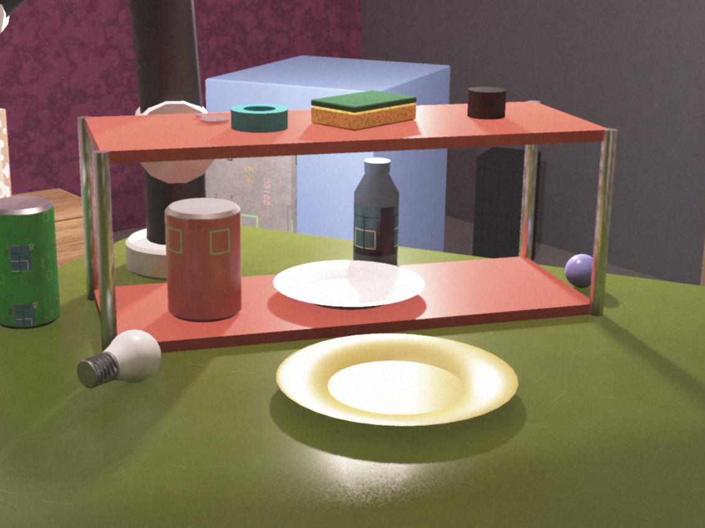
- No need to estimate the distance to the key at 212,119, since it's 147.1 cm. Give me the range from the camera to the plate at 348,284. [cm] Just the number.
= 158.1
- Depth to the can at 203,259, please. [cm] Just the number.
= 141.6
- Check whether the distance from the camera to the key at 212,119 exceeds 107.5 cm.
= Yes
